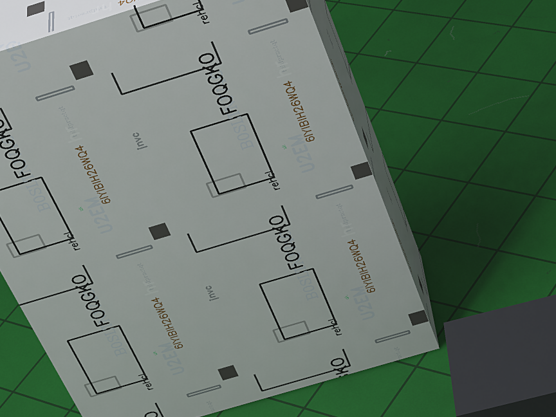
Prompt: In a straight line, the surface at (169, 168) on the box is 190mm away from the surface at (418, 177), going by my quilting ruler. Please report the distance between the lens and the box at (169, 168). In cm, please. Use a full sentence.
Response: The box at (169, 168) sits 76.5 centimeters from the camera.

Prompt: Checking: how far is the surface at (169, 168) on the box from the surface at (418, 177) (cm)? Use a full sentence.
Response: The 3D distance between the surface at (169, 168) on the box and the surface at (418, 177) comes to 19 centimeters.

